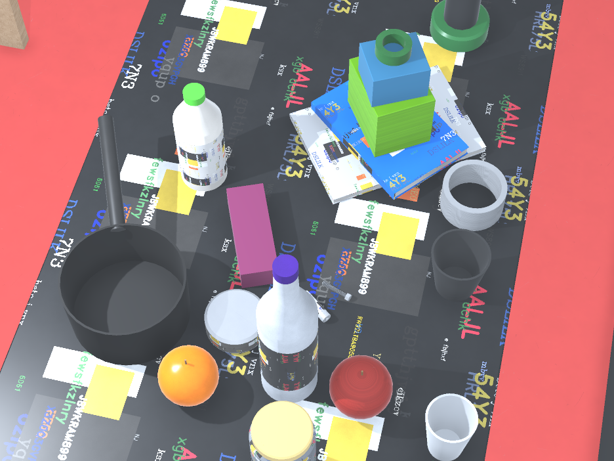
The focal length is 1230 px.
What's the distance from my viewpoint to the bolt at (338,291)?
1.72 m.
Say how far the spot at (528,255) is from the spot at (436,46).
0.99 m.
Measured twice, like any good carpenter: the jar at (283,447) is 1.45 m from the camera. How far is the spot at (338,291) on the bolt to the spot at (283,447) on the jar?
0.33 m.
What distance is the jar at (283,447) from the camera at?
1.45 m.
